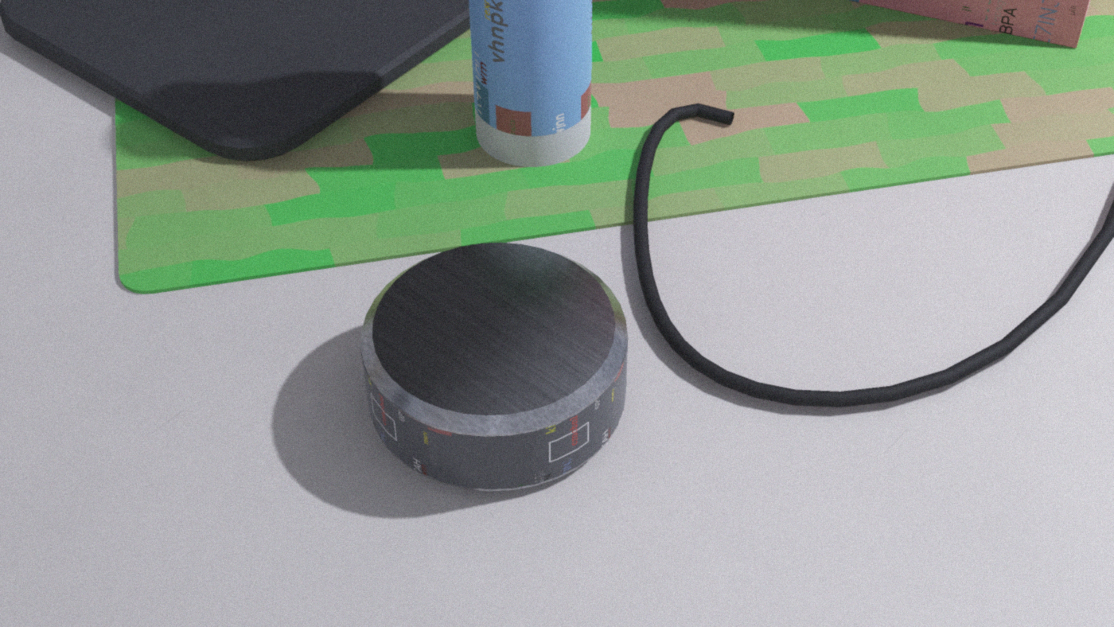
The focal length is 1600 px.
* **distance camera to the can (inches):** 19.5
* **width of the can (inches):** 3.2
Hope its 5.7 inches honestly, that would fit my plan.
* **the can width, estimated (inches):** 3.2
